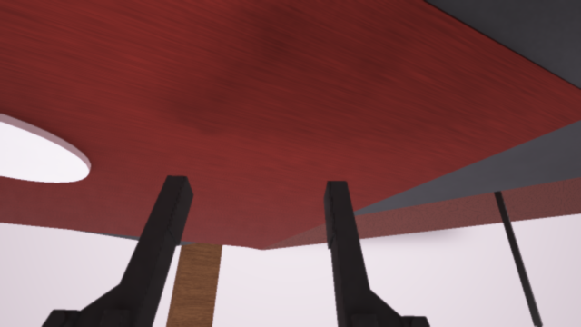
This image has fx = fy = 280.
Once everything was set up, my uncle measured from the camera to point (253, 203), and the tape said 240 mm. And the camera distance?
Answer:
240 mm
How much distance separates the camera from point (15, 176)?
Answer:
188 mm
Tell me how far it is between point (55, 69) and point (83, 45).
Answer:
21 mm
